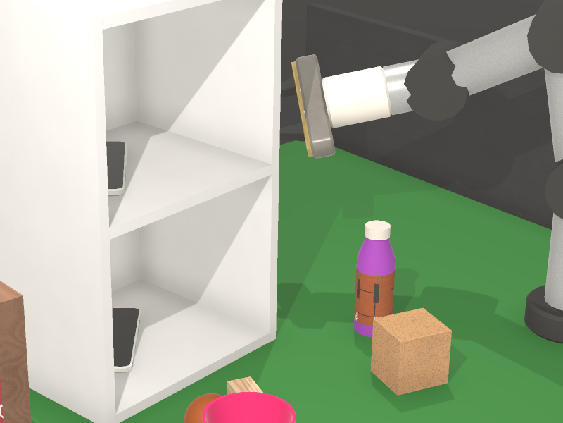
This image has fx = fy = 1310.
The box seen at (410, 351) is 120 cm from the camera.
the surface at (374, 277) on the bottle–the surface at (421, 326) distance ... 9 cm
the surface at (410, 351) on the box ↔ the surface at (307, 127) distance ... 27 cm
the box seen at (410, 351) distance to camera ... 120 cm
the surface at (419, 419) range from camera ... 118 cm
